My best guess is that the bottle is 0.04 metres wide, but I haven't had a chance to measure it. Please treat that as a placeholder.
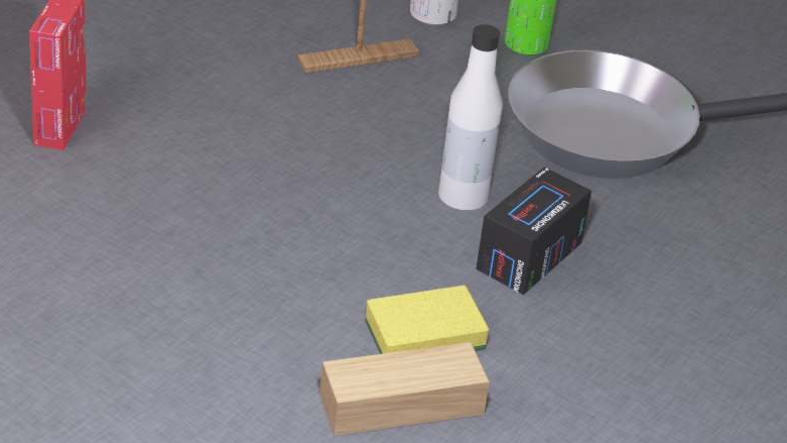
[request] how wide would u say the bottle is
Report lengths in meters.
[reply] 0.06
